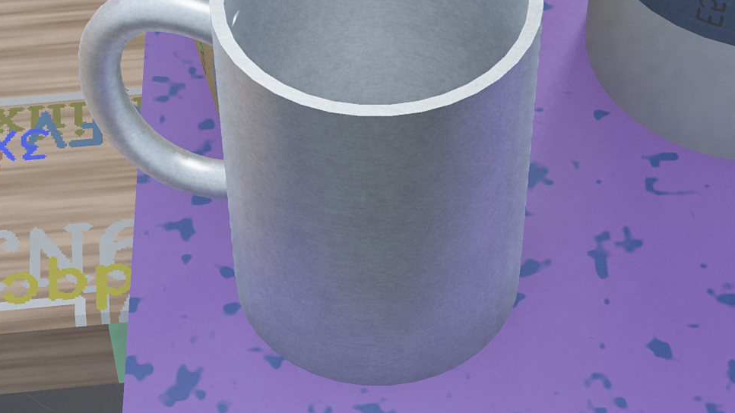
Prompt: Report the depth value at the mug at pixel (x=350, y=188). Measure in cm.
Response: 38.8 centimeters

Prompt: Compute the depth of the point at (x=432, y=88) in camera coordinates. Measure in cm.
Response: 45.6 centimeters

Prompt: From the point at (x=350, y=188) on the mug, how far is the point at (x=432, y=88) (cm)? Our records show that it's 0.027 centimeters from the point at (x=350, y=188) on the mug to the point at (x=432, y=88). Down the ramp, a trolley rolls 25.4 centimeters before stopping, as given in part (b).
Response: 0.027 centimeters can't be right. It looks like about 7.5 centimeters.

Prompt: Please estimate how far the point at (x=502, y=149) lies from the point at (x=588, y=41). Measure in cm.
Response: 12.1 centimeters

